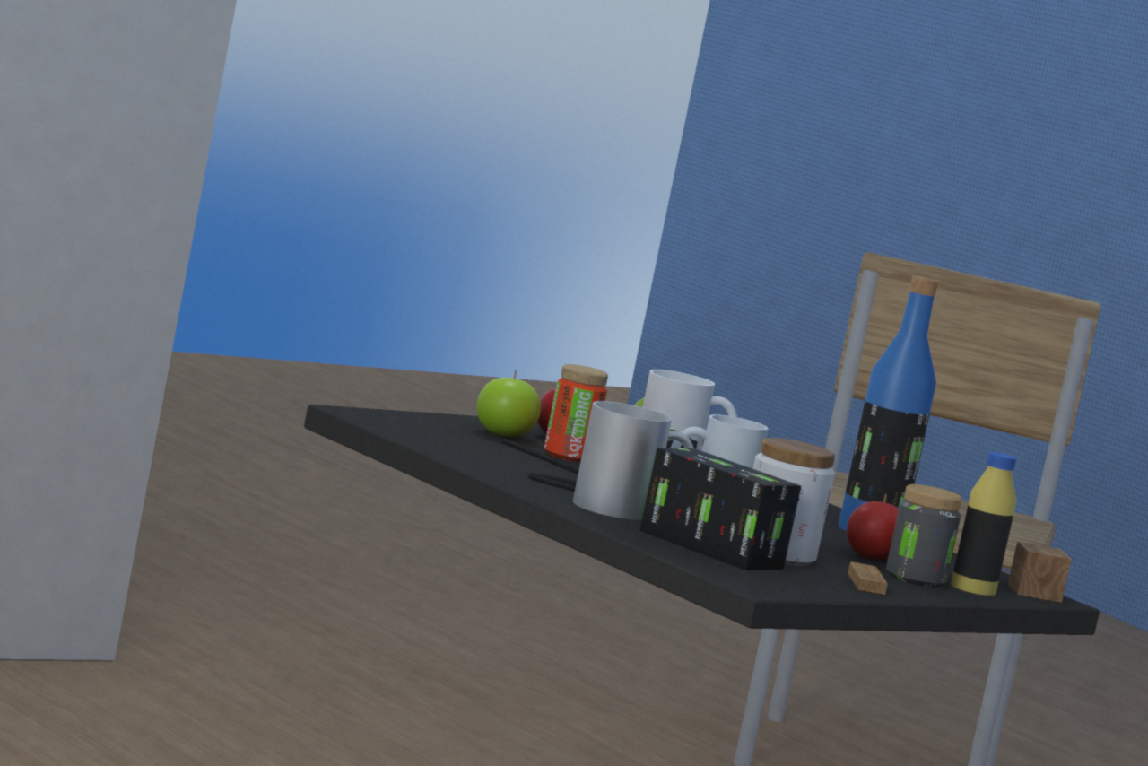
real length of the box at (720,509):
0.16 m
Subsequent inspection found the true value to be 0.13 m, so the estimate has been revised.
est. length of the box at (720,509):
0.13 m
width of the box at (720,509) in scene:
0.08 m
